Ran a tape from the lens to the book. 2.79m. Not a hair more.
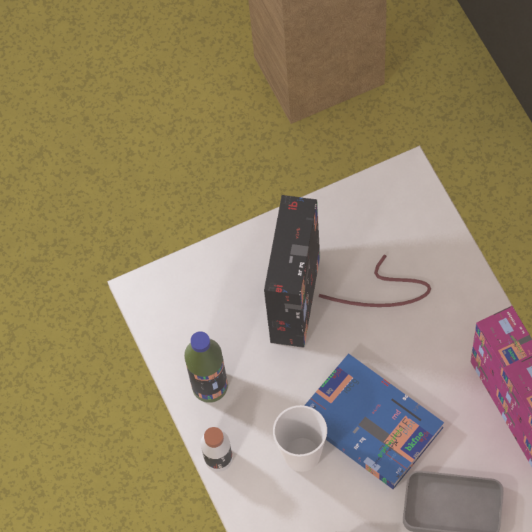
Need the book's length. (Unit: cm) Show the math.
Depth = 279.0 cm (from the question)
Edges: (322, 384), (419, 456)
Size in pixels = √((419 − 322)² + (456 − 384)²) = 121 px
Focal length ≈ 1730 px
True size = depth × size in pixels ÷ focal length = 279.0 × 121 ÷ 1730 = 19.5 cm
